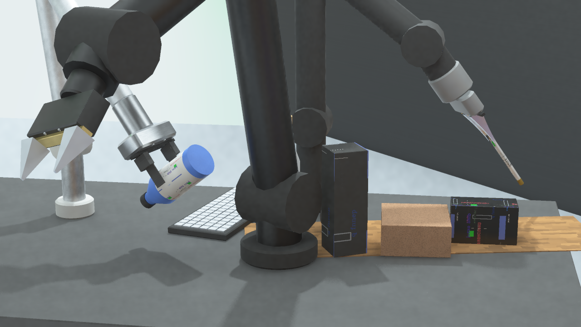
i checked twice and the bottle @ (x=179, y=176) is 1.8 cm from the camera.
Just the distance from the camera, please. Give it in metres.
I think there's been a mix-up: it looks like 1.8 m, not 1.8 cm.
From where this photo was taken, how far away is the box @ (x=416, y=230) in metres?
approximately 1.81 m
